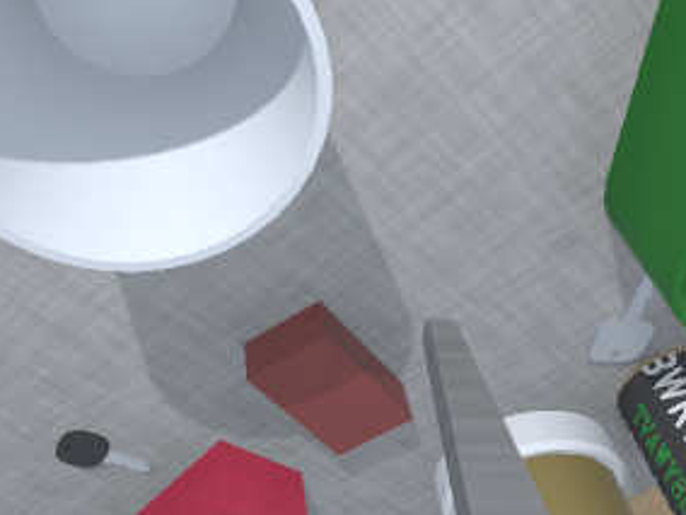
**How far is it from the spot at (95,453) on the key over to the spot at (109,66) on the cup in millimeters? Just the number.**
193

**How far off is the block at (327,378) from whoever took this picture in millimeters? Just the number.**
308

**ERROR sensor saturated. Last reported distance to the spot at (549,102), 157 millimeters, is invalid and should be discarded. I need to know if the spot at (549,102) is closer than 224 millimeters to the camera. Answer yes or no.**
No

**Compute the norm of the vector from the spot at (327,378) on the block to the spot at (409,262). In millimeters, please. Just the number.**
57

